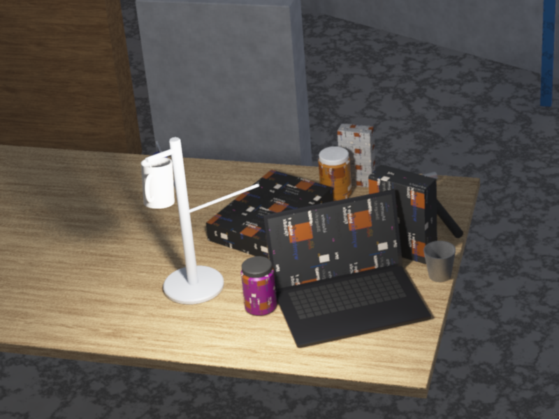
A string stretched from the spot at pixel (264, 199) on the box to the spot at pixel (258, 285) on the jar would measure 43cm.
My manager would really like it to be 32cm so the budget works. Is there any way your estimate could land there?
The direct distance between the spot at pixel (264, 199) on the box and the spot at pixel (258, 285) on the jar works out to 43cm.
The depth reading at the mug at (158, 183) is 314cm.
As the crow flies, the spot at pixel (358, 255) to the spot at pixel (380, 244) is 6cm.
